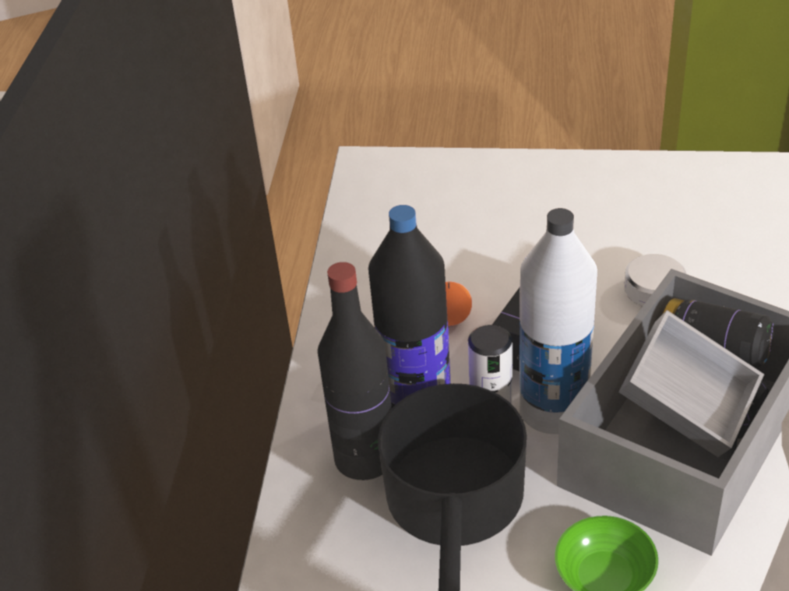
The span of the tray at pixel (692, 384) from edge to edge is 0.15 m.
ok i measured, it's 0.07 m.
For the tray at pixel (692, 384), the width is 0.07 m.
